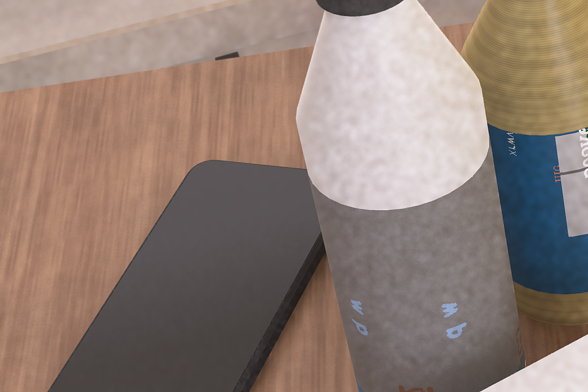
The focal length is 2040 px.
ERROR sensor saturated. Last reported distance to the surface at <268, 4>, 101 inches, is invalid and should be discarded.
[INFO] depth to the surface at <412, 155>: 24 inches.
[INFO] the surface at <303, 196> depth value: 31 inches.
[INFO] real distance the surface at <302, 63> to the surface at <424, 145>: 11 inches.
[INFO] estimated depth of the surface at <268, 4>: 80 inches.
